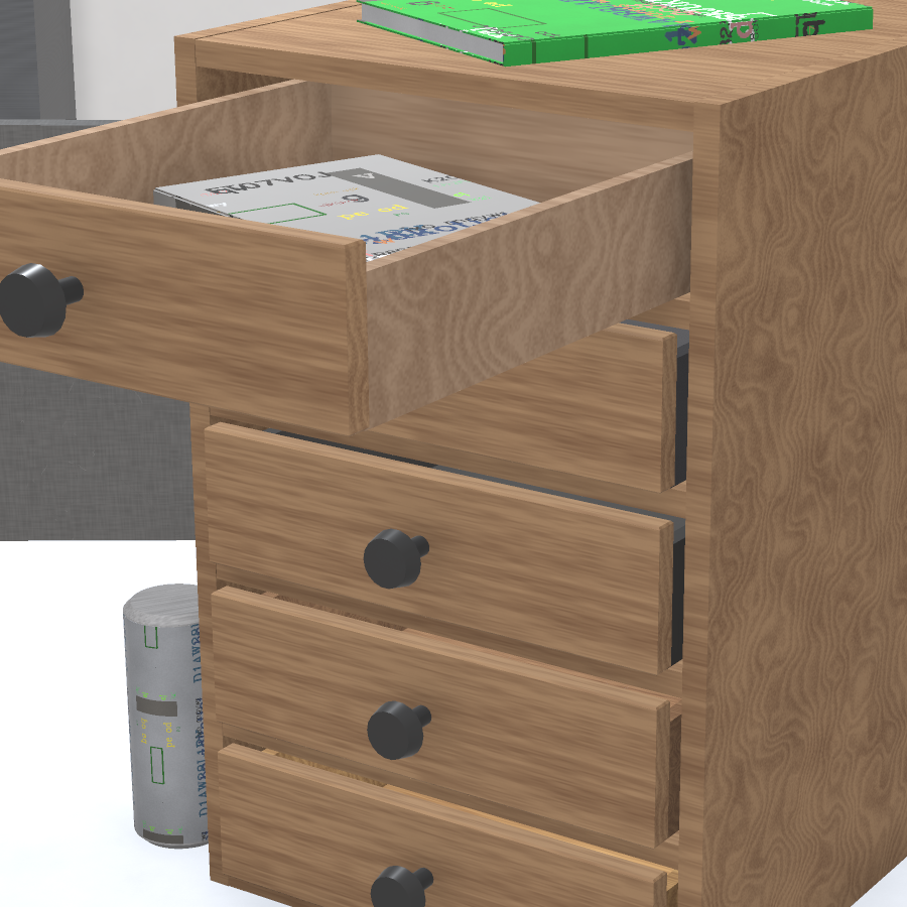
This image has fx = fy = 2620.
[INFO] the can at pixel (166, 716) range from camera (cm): 137
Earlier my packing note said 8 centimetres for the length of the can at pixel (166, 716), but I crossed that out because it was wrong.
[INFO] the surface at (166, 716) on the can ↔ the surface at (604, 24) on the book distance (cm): 44
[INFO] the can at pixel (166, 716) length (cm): 14
